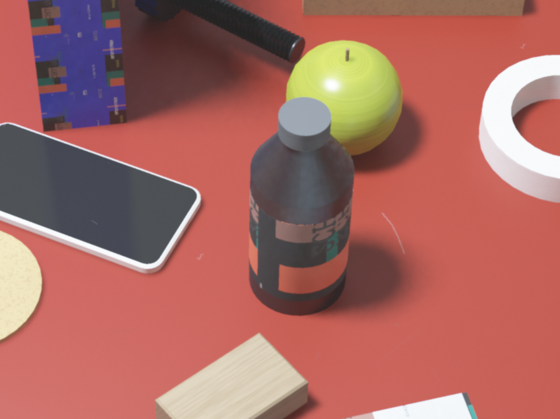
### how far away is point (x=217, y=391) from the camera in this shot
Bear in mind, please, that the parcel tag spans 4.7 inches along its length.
approximately 40.6 inches

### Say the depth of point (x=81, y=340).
approximately 42.6 inches

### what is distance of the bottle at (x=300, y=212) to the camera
approximately 40.1 inches

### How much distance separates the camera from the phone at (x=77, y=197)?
approximately 45 inches

